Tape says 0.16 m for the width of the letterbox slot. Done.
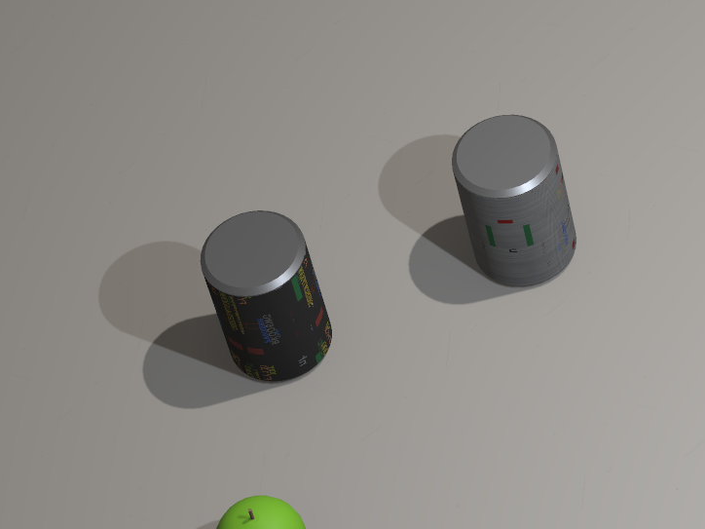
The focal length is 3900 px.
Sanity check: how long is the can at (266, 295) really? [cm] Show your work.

Depth ≈ 272.2 cm
Edges: (240, 215), (294, 377)
Apparent size = sqrt((294 - 240)^2 + (377 - 215)^2) = 171 px
Real size = depth * apparent size / focal length = 272.2 * 171 / 3900 = 11.9 cm
